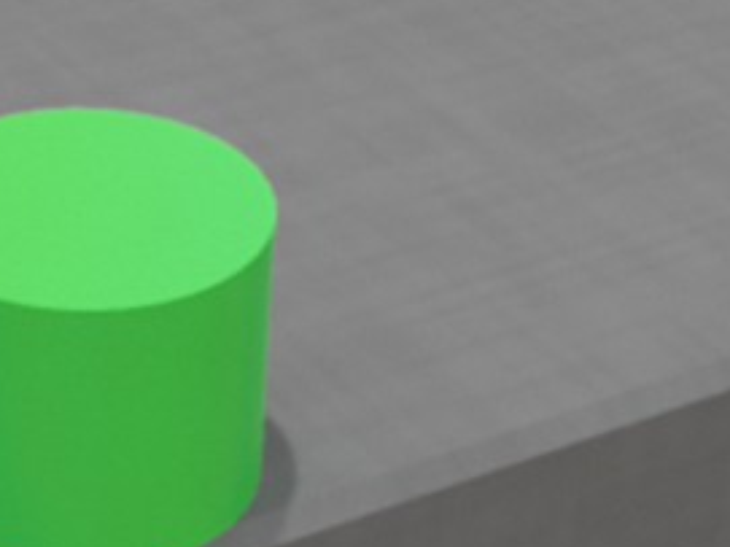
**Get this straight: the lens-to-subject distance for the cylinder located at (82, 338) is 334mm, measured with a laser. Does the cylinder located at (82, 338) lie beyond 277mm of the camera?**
yes

